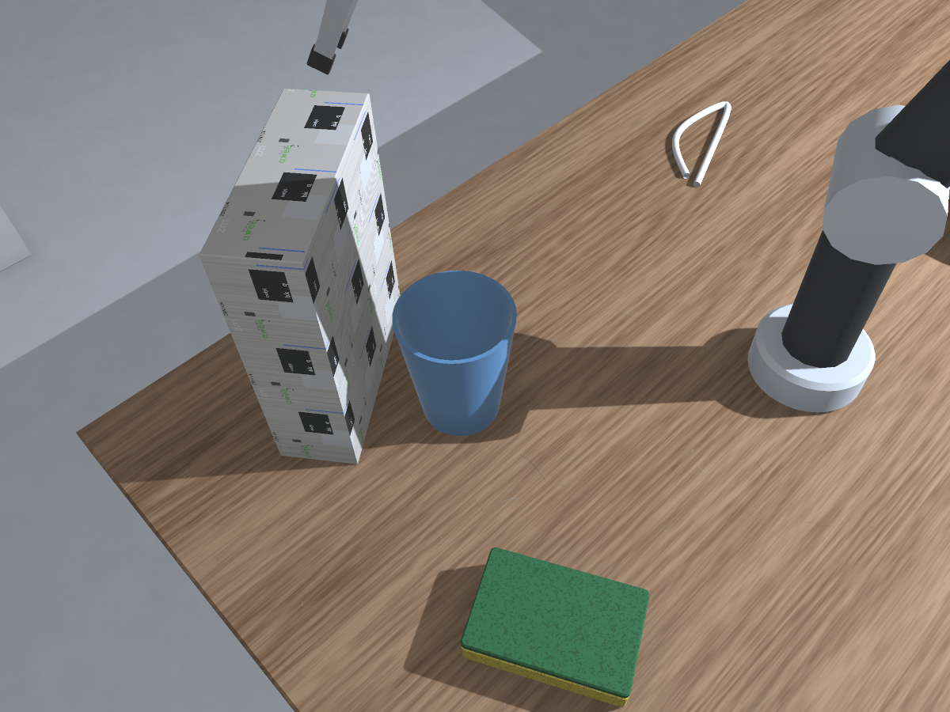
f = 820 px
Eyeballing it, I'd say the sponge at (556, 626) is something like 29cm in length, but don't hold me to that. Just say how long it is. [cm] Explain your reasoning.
Distance from the camera: about 50.1 cm
Edge pixels: (475, 599), (638, 649)
Apparent size = sqrt((638 - 475)^2 + (649 - 599)^2) = 170 px
Real size = distance from the camera * apparent size / focal length = 50.1 * 170 / 820 = 10.4 cm
